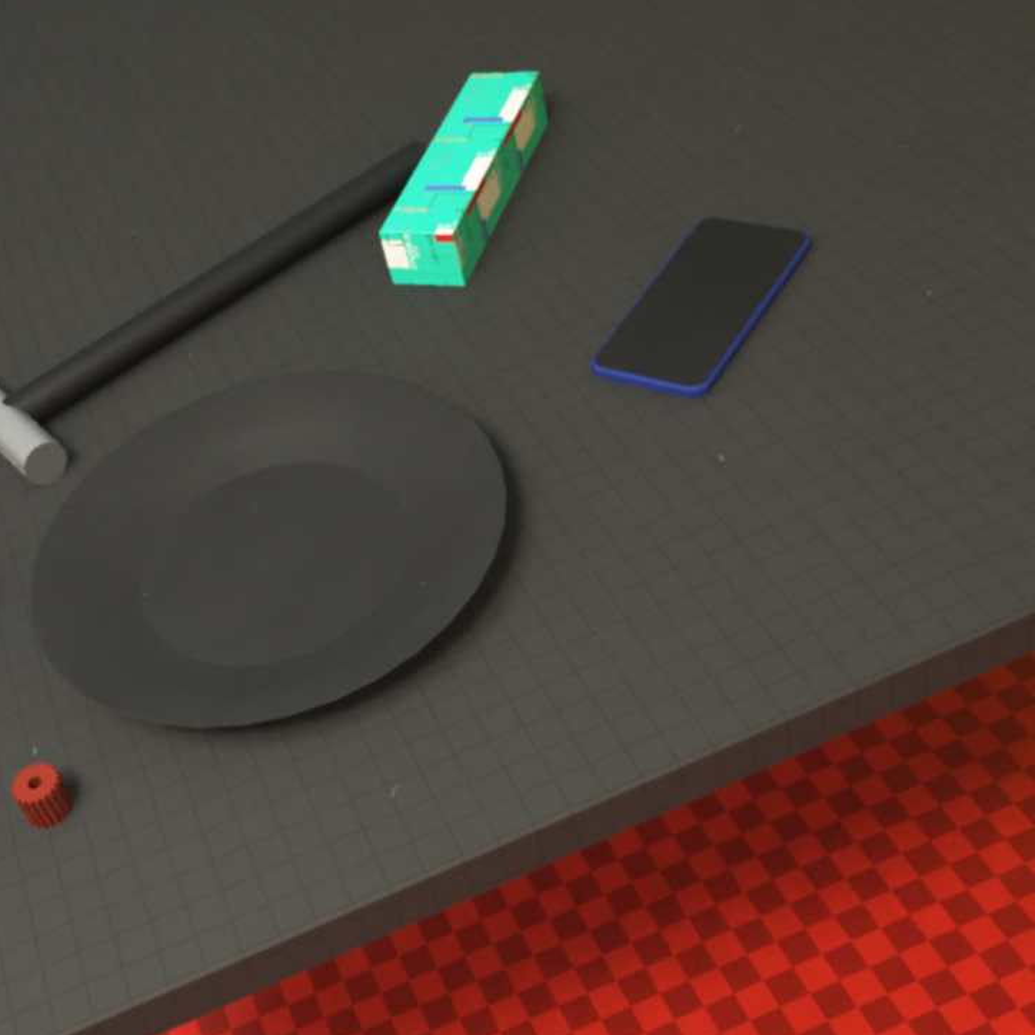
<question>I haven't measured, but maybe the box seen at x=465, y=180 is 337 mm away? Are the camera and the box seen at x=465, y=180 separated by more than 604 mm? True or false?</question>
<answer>True</answer>
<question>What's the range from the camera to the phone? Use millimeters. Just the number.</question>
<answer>869</answer>
